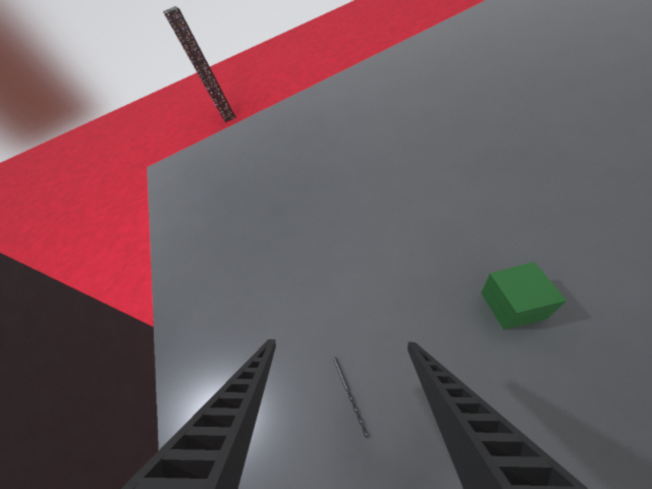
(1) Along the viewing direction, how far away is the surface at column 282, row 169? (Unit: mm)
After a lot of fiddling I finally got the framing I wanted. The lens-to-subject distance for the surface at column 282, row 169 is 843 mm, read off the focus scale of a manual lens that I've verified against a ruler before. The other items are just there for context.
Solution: 843 mm.
